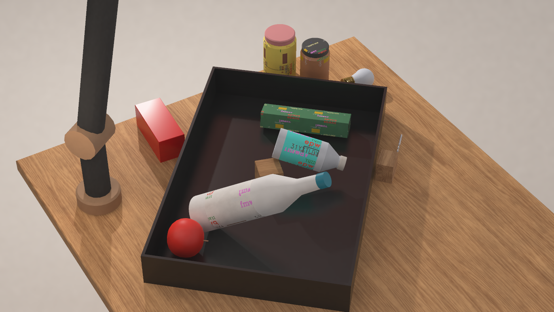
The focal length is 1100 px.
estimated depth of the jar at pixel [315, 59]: 250 centimetres
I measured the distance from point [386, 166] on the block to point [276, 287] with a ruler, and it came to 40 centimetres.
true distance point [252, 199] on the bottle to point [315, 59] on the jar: 51 centimetres
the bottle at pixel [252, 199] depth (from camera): 209 centimetres
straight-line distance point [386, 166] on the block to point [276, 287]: 40 centimetres
